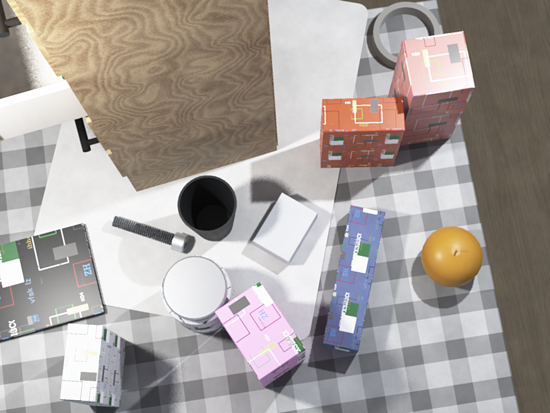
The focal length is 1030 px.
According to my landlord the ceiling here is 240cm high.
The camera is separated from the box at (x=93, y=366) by 117.8cm.
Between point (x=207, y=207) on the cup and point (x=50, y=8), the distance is 58.4cm.
